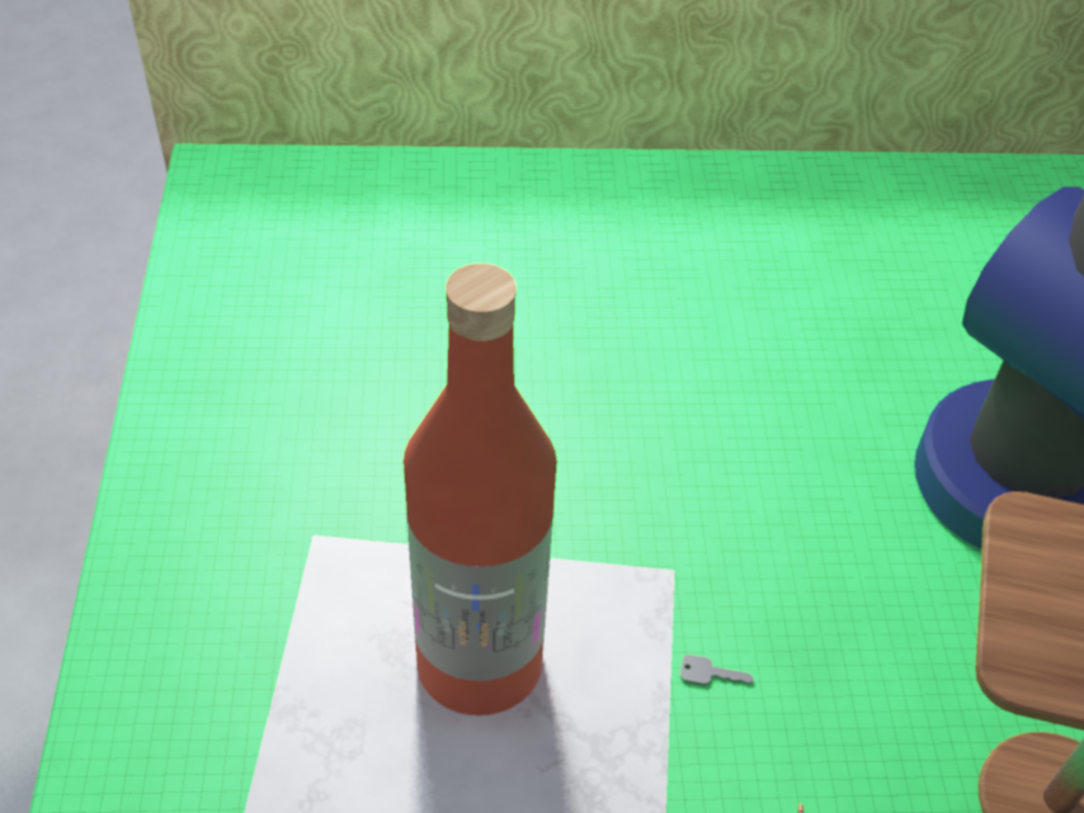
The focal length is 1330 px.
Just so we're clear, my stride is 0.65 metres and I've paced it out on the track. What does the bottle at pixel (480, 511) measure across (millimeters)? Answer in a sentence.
The true width of the bottle at pixel (480, 511) is 72 mm.

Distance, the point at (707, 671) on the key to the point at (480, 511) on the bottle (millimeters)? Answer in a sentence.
Measured point to point, the point at (707, 671) on the key and the point at (480, 511) on the bottle are 234 mm apart.

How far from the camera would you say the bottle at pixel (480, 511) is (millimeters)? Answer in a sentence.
Measured from the camera, the bottle at pixel (480, 511) is 626 mm away.

